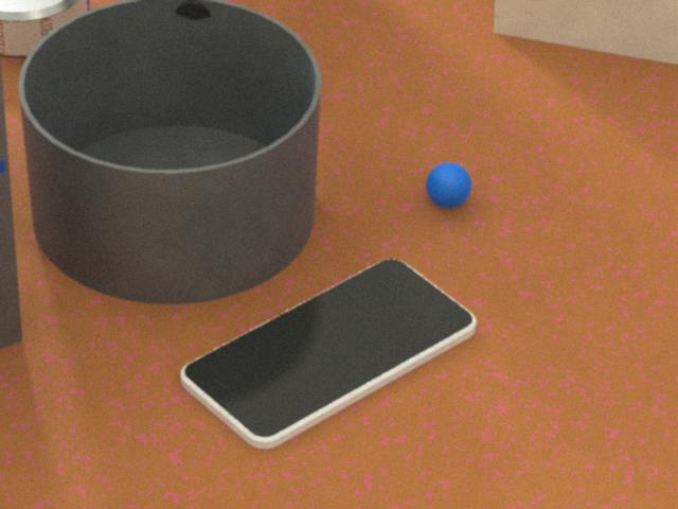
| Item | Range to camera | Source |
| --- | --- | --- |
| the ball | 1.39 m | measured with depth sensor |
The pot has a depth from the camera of 1.45 m.
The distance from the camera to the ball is 1.39 m.
